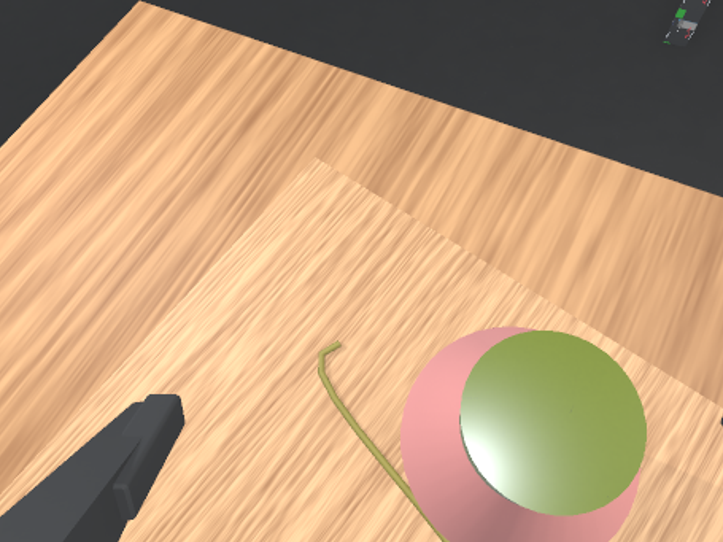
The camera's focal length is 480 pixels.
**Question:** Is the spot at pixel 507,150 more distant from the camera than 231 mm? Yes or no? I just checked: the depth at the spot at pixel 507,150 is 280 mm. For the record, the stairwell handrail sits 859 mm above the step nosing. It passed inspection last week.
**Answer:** yes

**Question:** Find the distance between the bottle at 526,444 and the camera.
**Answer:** 75 mm

